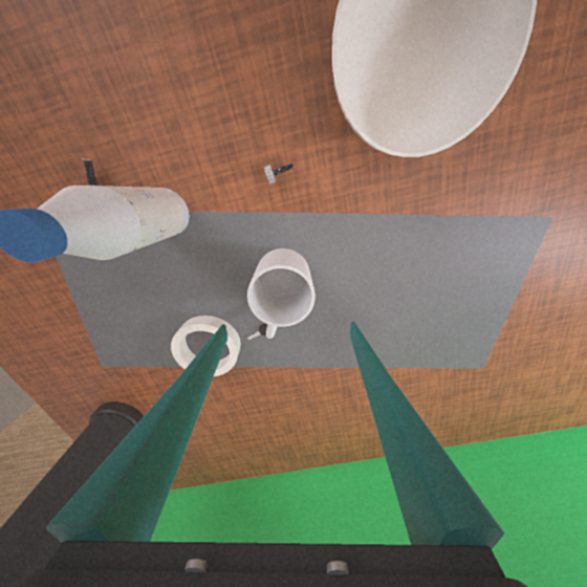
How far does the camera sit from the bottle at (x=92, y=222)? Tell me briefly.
158 millimeters.
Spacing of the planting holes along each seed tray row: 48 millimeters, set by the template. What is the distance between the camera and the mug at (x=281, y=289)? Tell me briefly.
Roughly 326 millimeters.
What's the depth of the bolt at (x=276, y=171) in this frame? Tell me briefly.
257 millimeters, roughly.
